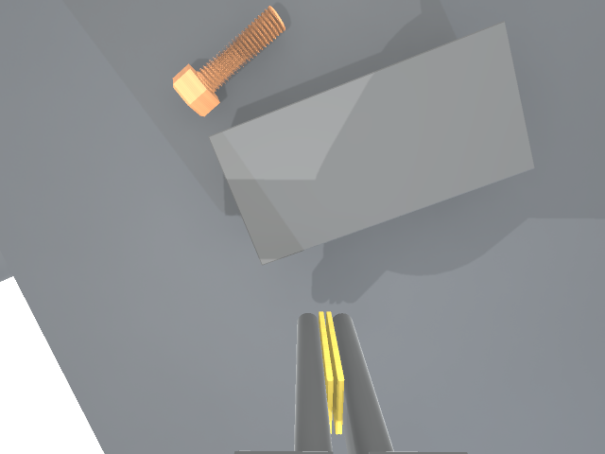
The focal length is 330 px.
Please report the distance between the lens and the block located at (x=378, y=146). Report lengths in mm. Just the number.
112
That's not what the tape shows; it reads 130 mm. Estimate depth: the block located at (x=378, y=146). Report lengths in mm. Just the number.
130
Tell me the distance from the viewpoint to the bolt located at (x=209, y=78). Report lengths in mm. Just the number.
143
